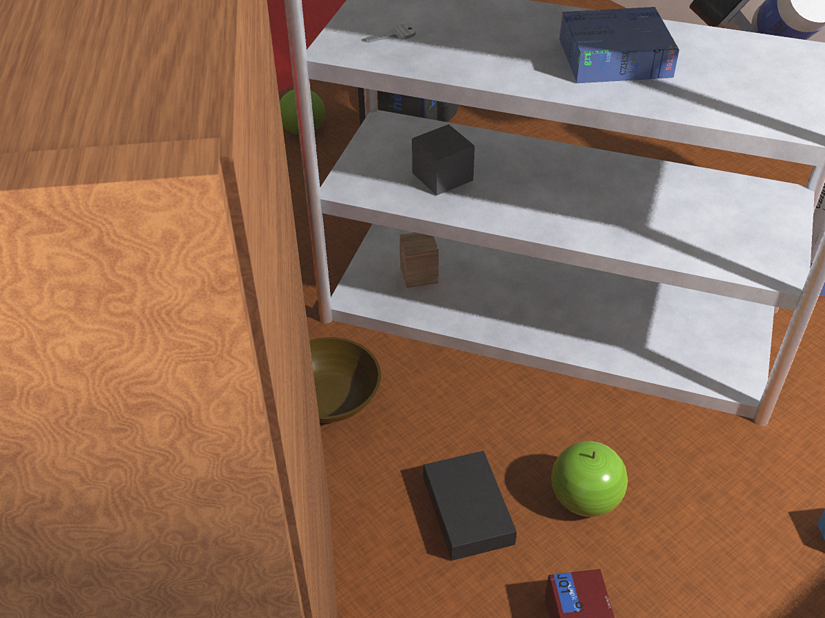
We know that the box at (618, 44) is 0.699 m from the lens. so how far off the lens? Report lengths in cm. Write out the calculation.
Depth: about 69.9 cm, as given
There's nothing to calculate: the depth is 69.9 cm.
